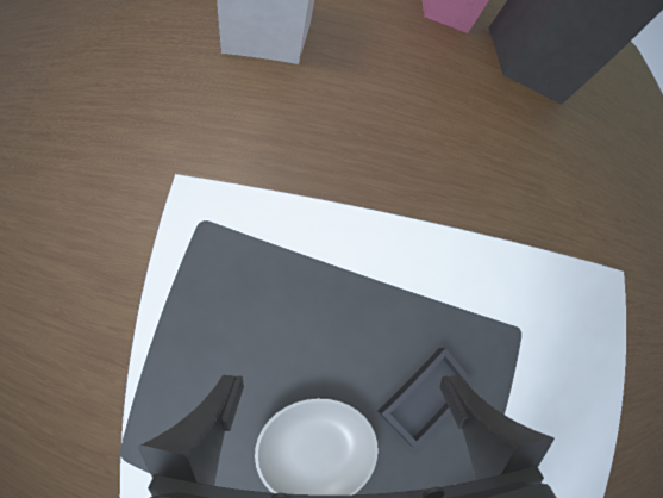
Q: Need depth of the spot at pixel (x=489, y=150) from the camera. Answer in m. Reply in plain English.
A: The camera sees the spot at pixel (x=489, y=150) at a depth of 1.374 metres.
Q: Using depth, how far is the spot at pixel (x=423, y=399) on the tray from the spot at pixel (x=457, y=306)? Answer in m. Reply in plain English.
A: The 3D distance between the spot at pixel (x=423, y=399) on the tray and the spot at pixel (x=457, y=306) comes to 0.115 metres.
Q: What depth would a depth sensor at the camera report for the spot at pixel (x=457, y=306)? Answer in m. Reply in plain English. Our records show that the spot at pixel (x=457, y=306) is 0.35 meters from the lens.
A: Along the camera's viewing axis, the spot at pixel (x=457, y=306) is 0.35 metres out.
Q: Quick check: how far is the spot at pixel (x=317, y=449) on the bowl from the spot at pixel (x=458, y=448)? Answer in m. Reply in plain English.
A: The spot at pixel (x=317, y=449) on the bowl and the spot at pixel (x=458, y=448) are 0.161 metres apart.
